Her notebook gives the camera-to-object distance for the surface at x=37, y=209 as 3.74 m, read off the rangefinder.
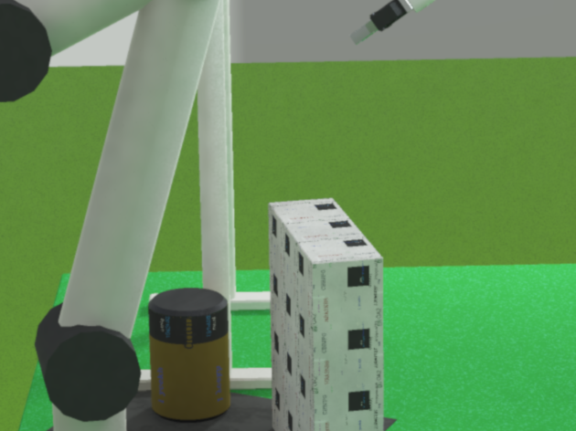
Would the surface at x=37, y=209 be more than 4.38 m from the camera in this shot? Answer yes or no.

No.

